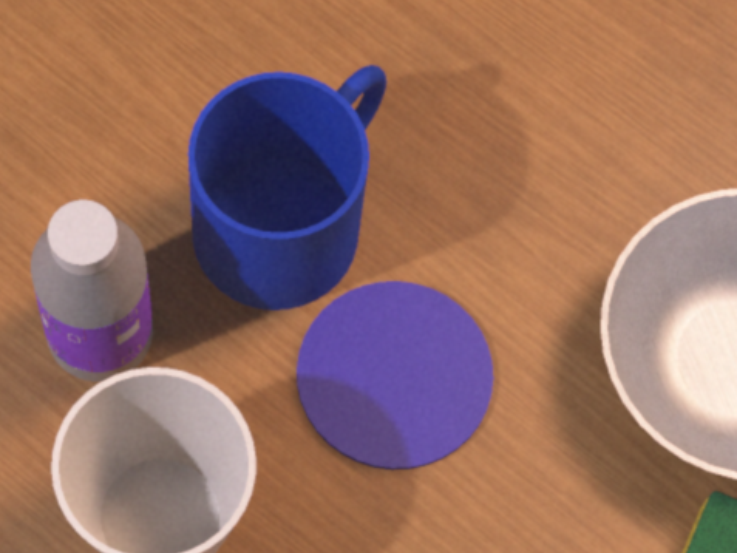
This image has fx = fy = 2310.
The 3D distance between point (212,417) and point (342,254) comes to 11cm.
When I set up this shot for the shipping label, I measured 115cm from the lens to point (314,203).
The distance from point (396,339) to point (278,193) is 9cm.
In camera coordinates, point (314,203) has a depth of 115cm.
